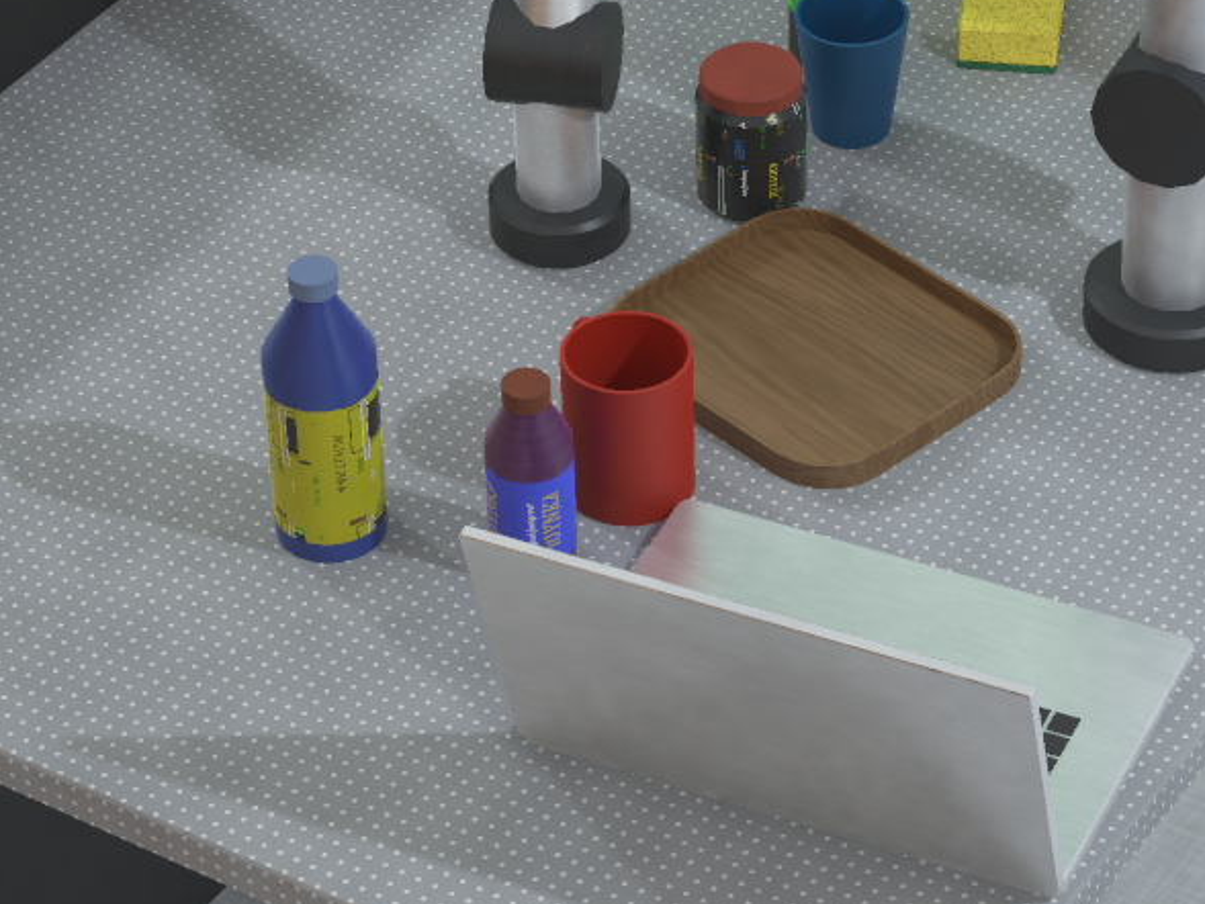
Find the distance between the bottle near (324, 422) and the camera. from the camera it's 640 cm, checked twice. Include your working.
Depth = 640.0 cm (from the question)
So the depth is 640.0 cm.
